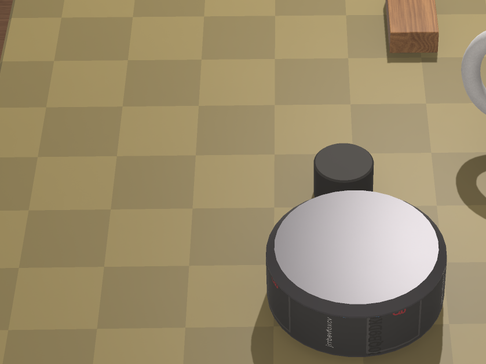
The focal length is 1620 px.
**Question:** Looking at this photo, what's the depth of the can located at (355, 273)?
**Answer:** 743 mm

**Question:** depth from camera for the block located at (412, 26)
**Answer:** 918 mm

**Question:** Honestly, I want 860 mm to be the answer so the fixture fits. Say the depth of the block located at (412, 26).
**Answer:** 918 mm

